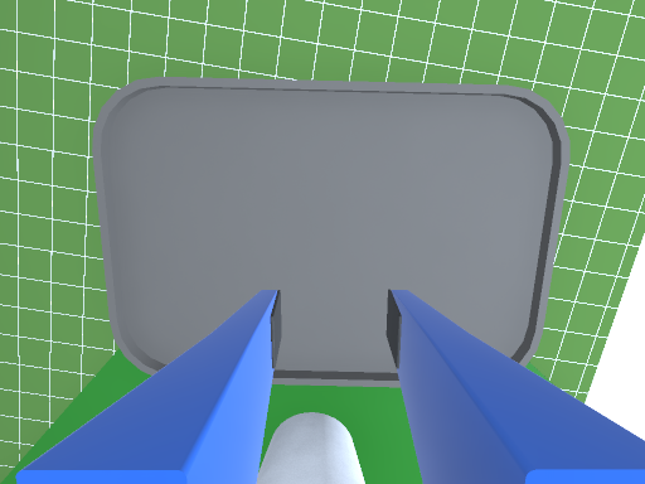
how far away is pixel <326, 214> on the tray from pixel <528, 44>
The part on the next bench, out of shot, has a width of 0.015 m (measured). Around 0.126 m
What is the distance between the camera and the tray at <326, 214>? Around 0.221 m
